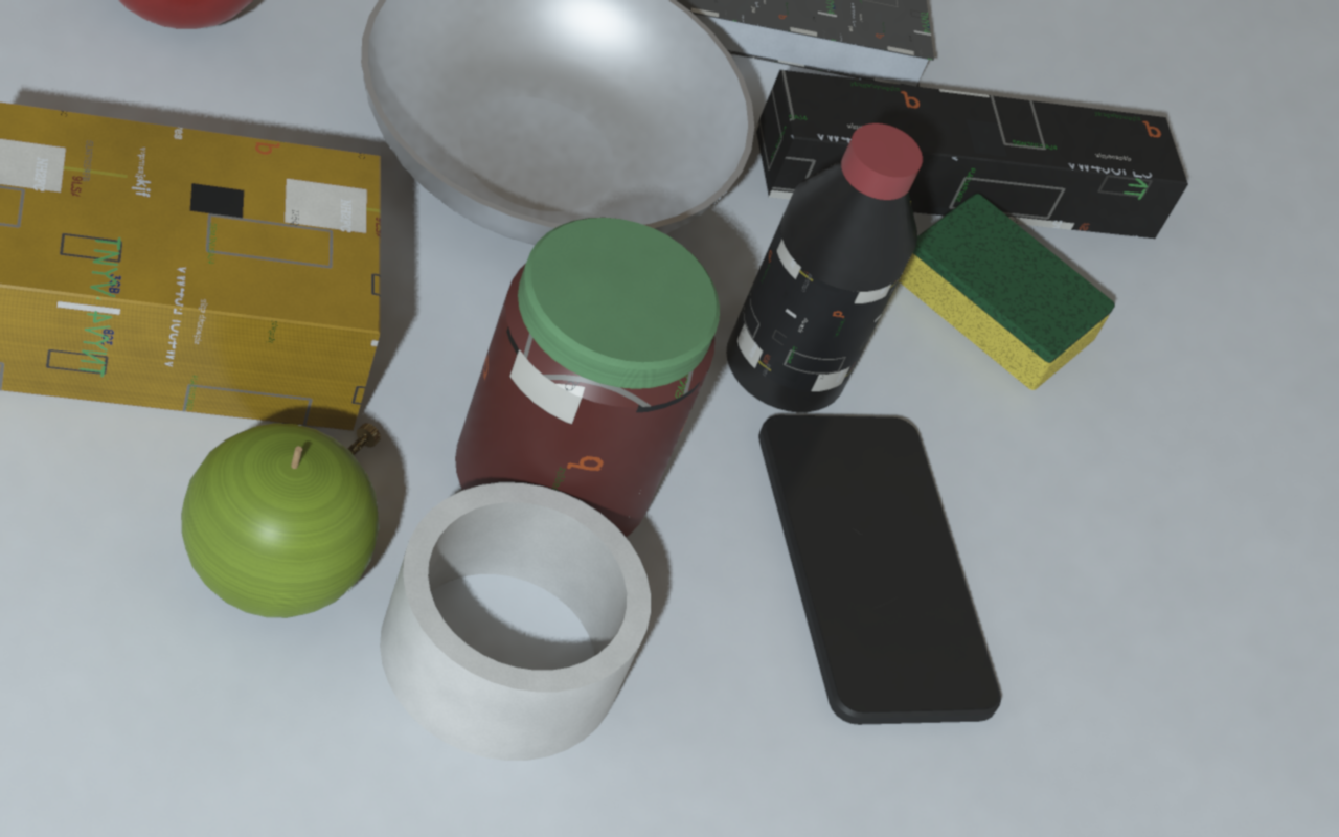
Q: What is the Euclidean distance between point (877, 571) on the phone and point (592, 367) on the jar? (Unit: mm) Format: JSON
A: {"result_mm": 182}
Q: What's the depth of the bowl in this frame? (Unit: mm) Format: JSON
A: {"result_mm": 1159}
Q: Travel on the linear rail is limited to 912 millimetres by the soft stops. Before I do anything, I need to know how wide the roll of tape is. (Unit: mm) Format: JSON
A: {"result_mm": 92}
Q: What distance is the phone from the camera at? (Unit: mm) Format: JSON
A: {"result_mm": 1029}
